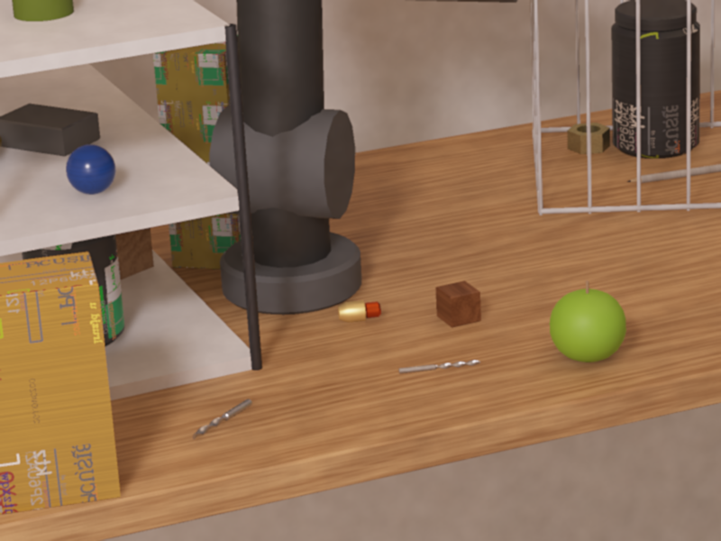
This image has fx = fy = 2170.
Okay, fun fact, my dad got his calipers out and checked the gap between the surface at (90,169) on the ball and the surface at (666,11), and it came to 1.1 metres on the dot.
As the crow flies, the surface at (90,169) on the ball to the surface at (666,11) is 1.1 metres.
